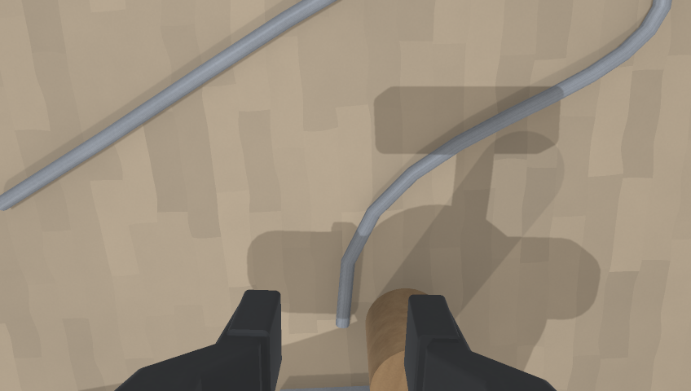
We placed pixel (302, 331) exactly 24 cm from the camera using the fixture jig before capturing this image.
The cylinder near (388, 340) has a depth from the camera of 19.8 cm.
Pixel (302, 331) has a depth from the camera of 24 cm.
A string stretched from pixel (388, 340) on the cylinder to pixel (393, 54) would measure 11.7 cm.
